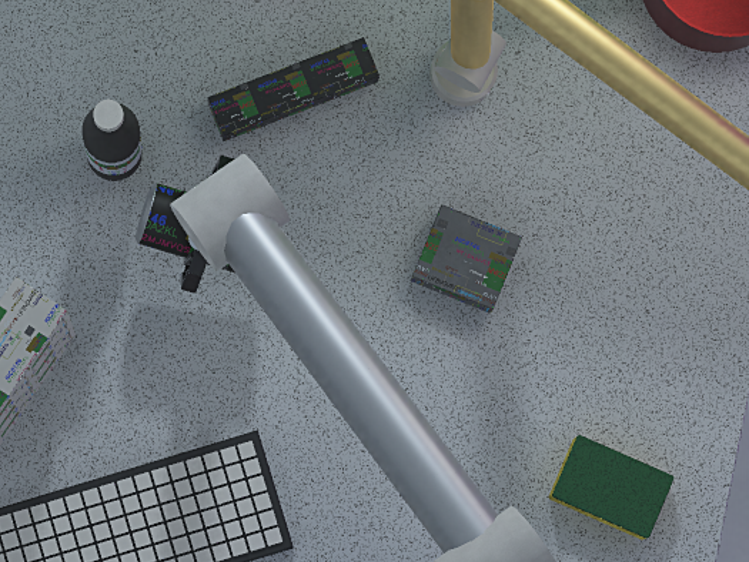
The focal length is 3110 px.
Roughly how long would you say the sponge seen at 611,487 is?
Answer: approx. 0.4 ft
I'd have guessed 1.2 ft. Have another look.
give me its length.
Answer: approx. 0.4 ft
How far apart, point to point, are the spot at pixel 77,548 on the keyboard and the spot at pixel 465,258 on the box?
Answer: approx. 1.7 ft
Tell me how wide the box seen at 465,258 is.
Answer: approx. 0.3 ft
